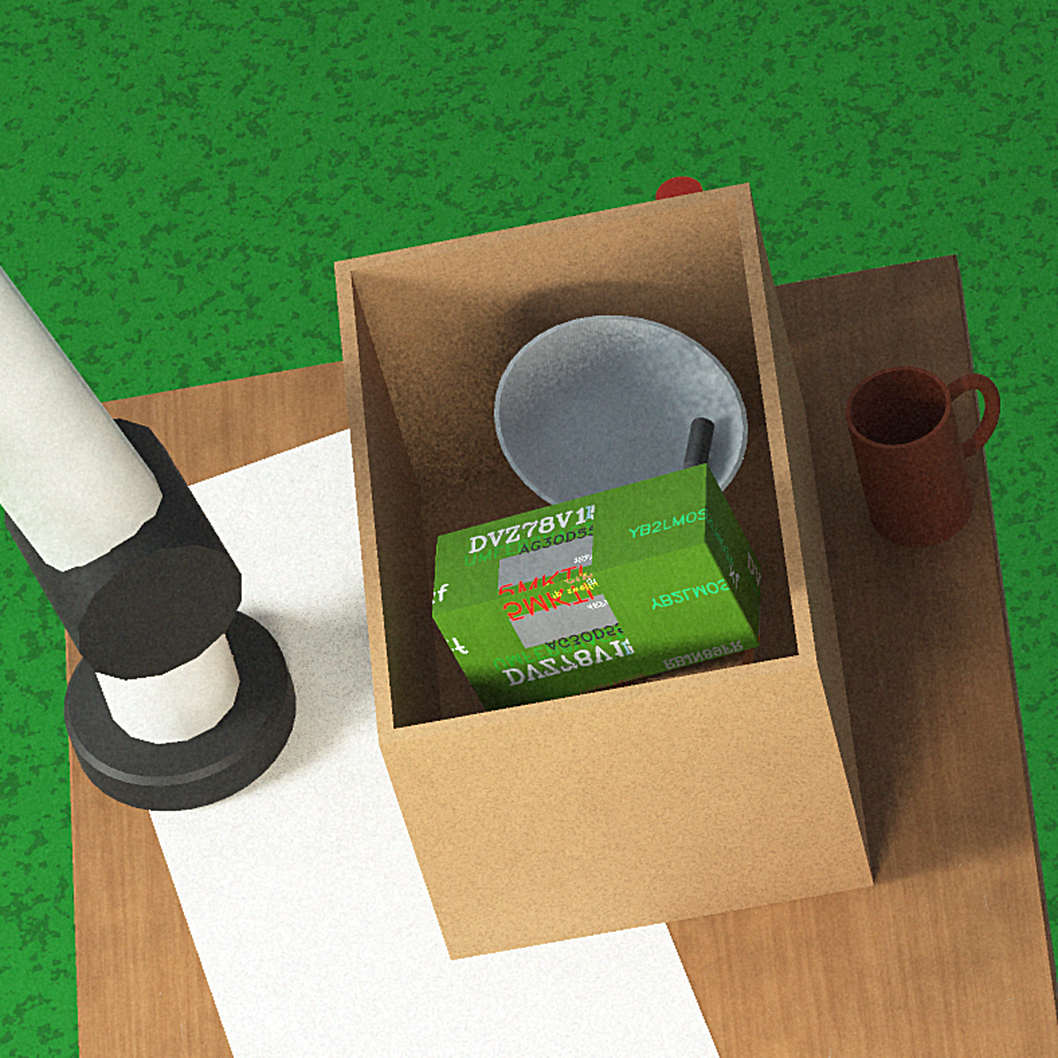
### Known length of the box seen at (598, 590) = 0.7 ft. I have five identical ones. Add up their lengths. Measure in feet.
3.5 ft

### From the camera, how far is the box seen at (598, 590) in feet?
16.1 ft

